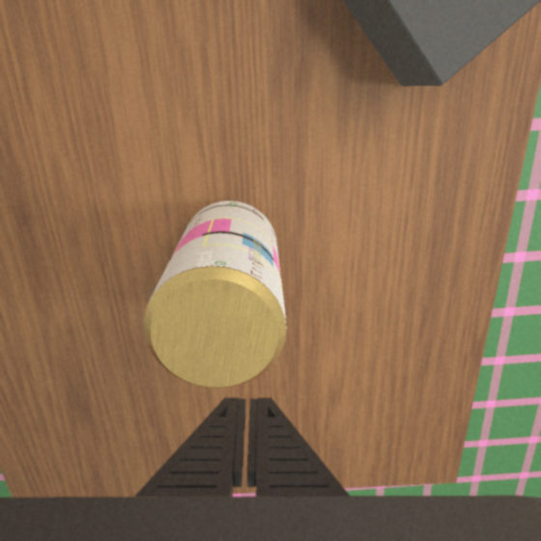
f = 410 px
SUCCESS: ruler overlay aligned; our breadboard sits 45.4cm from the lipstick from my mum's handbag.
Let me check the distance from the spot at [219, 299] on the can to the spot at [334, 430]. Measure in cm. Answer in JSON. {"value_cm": 25}
